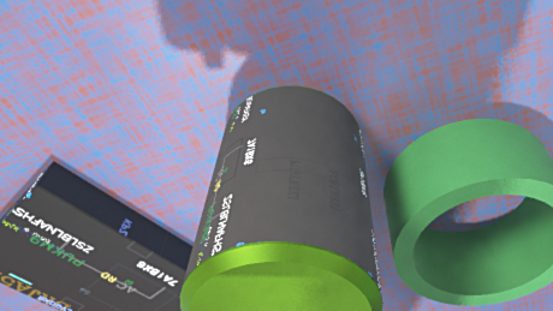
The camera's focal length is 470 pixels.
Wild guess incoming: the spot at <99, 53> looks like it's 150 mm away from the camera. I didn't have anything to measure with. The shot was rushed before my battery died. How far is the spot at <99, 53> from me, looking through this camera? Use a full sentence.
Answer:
The distance between the lens and the spot at <99, 53> is 233 mm.
